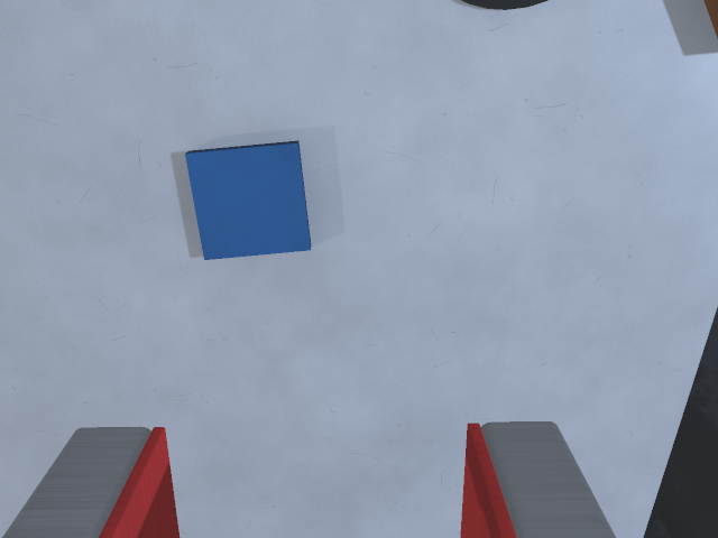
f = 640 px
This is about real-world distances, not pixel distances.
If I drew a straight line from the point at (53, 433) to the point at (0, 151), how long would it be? Looks like 151 mm.
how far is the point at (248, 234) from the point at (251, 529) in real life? Around 181 mm.
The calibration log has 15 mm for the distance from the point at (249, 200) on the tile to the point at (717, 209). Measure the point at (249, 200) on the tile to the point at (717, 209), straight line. I think there's been a mix-up: it looks like 227 mm, not 15 mm.
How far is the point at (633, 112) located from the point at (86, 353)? Roughly 293 mm.
